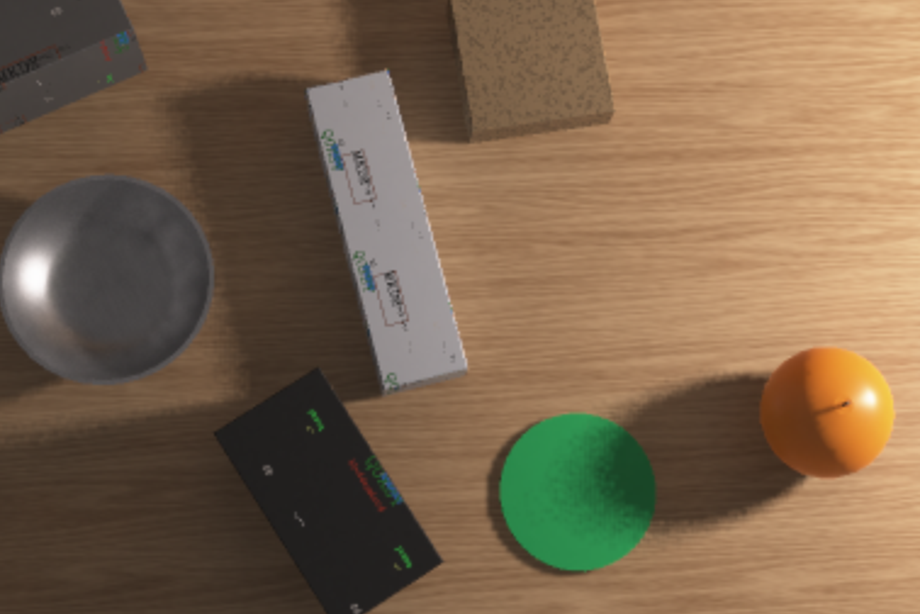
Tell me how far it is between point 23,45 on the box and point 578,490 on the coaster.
about 417 mm
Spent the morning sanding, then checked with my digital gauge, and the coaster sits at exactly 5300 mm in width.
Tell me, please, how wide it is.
About 94 mm, going by the photo. Is 5300 mm a typo?
